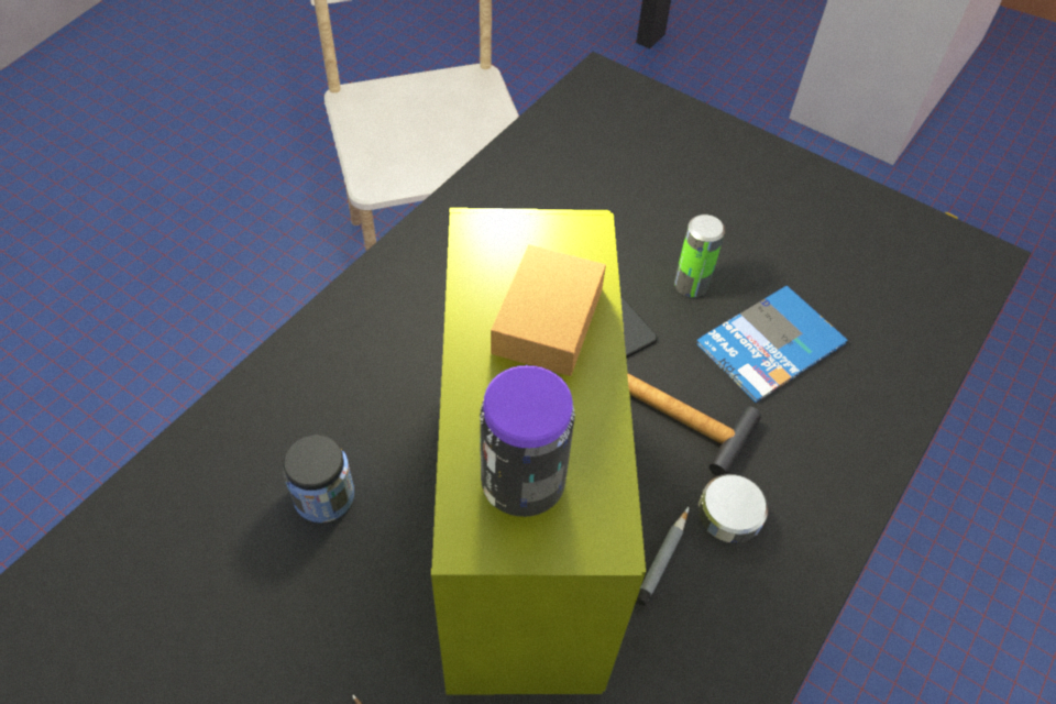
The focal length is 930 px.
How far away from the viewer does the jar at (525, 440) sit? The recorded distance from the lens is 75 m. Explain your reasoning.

75 m can't be right, so I'll go by the picture.
Real size ~ 7.3 cm
Endpoints: (481, 441), (571, 441)
Size in the image = 571 - 481 = 90 px
Depth = focal length * real size / size in the image = 930 * 7.3 / 90 = 75.4 cm
